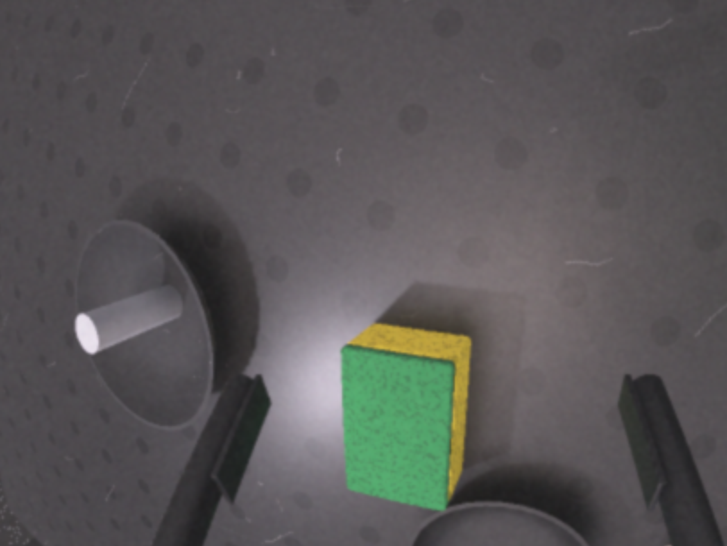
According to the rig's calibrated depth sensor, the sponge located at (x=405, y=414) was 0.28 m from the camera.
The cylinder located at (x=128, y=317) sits 0.341 m from the camera.
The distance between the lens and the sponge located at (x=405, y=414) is 0.28 m.
